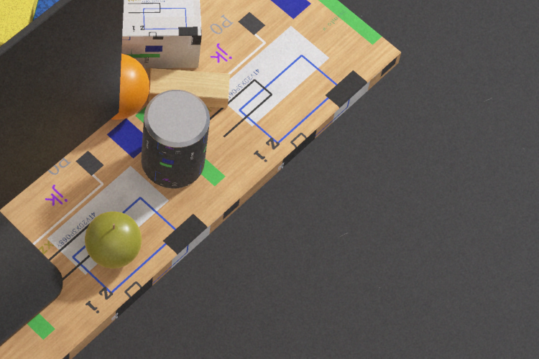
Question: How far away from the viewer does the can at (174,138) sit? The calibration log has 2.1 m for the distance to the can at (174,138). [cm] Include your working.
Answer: Depth: about 210.0 cm, as given
So the depth is 210.0 cm.
